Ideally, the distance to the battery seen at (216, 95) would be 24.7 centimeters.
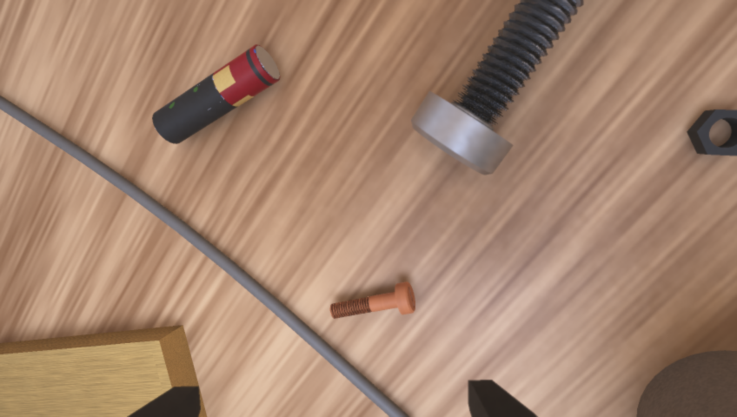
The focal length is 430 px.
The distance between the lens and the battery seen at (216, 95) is 15.3 centimeters.
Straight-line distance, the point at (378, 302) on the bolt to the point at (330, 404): 5.6 centimeters.
